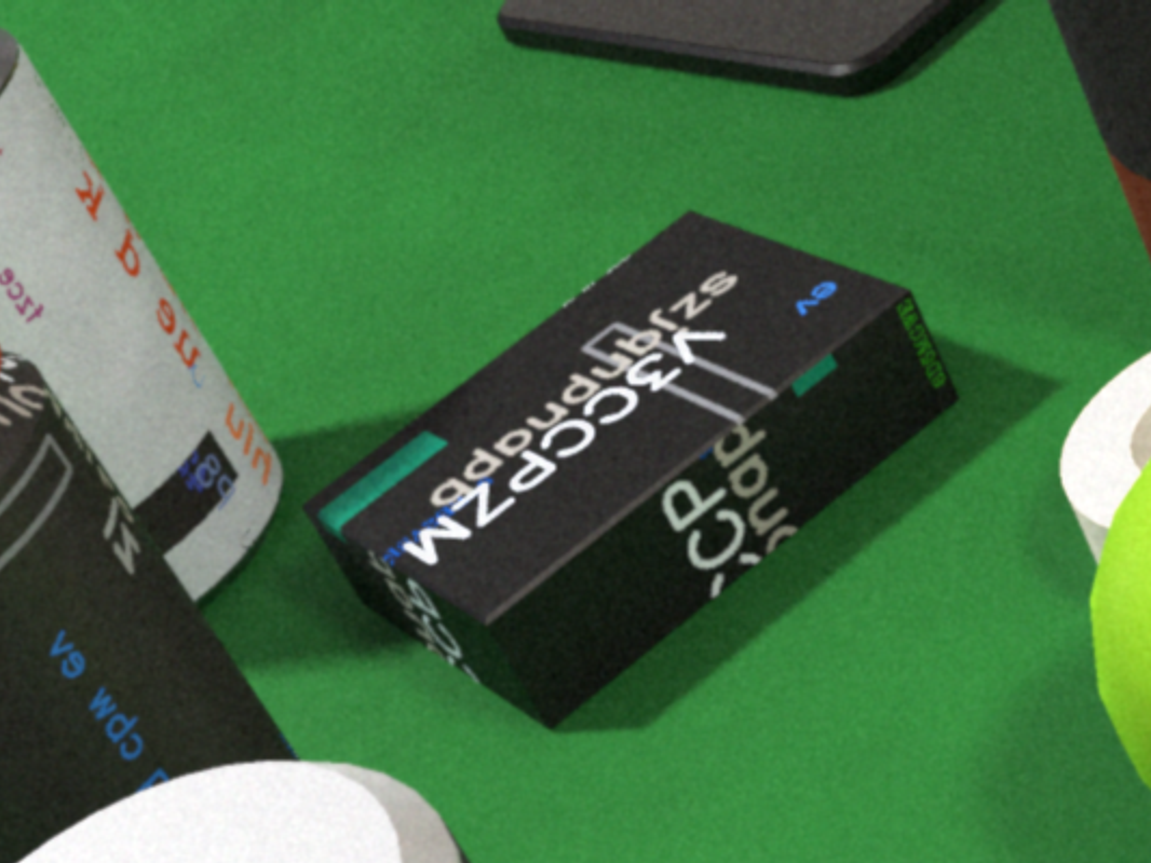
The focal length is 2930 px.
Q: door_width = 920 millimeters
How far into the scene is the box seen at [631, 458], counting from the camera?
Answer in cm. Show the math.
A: Actual size ~ 10.3 cm
Endpoints: (407, 633), (857, 269)
Apparent size = sqrt((857 - 407)**2 + (633 - 269)**2) = 579 px
Distance = focal length * actual size / apparent size = 2930 * 10.3 / 579 = 52.1 cm
